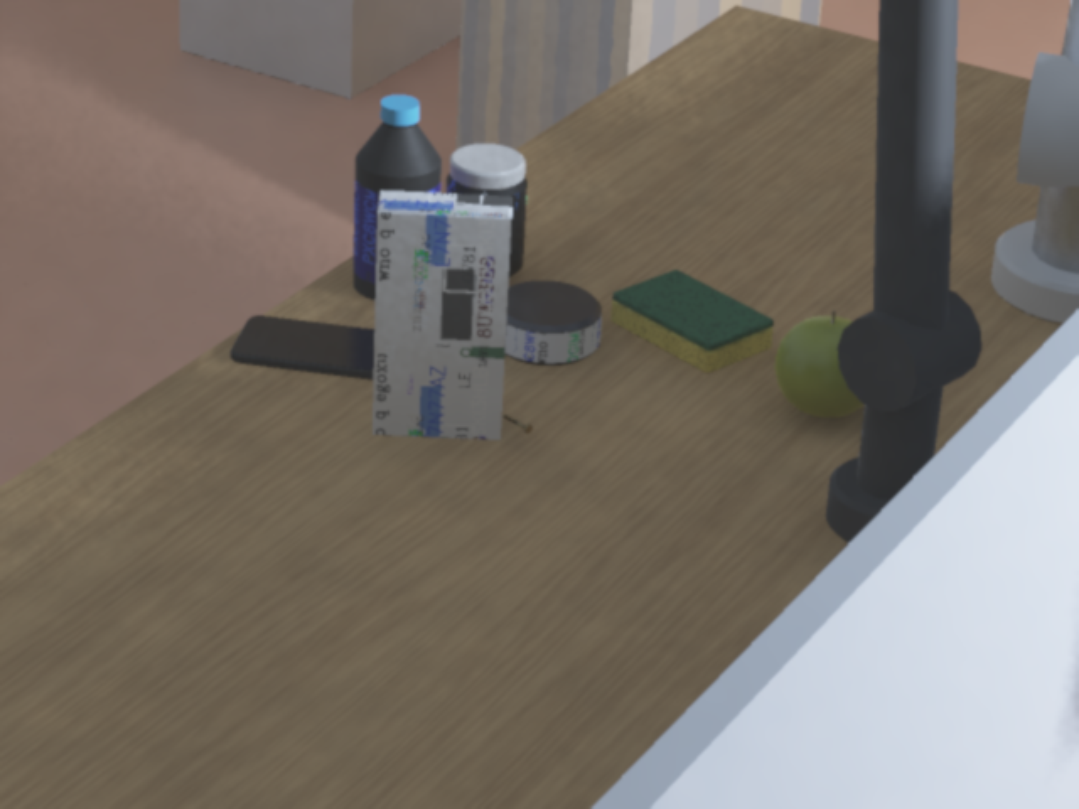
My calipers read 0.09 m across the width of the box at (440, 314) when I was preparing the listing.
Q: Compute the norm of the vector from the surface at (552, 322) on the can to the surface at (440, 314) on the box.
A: 0.16 m
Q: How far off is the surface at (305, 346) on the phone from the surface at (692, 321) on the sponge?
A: 0.29 m
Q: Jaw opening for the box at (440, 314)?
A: 0.09 m
